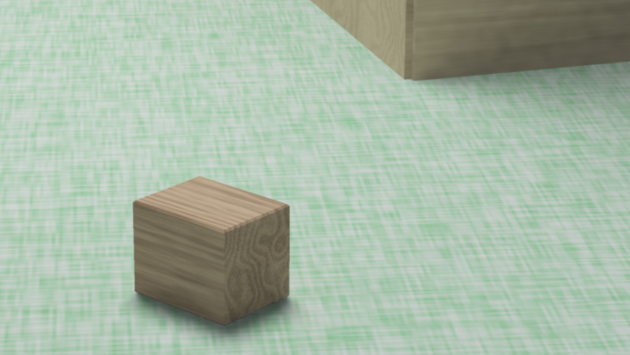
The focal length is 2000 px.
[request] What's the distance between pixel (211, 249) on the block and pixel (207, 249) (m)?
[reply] The distance is about 0.002 metres.
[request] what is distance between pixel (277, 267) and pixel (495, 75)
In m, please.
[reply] Just about 0.282 metres.
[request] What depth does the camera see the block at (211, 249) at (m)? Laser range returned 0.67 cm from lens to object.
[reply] That 0.67 cm doesn't fit this picture. I'd estimate 0.67 metres.
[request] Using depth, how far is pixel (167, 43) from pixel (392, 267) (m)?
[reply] Around 0.297 metres.
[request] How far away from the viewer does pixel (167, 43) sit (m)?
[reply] About 0.988 metres.
